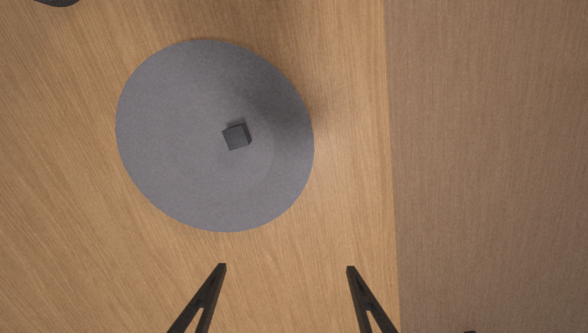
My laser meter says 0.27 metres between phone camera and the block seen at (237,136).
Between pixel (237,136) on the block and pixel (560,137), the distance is 1.7 metres.
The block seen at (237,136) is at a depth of 0.27 metres.
